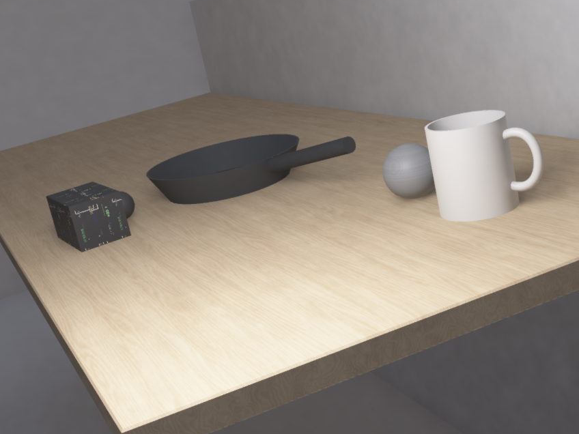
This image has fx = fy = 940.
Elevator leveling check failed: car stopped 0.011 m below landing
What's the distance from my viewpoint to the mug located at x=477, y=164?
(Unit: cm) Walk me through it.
Real size: about 11.3 cm
Endpoints: (433, 173), (542, 153)
Apparent size = sqrt((542 - 433)^2 + (173 - 153)^2) = 111 px
Depth = focal length * real size / apparent size = 940 * 11.3 / 111 = 95.7 cm
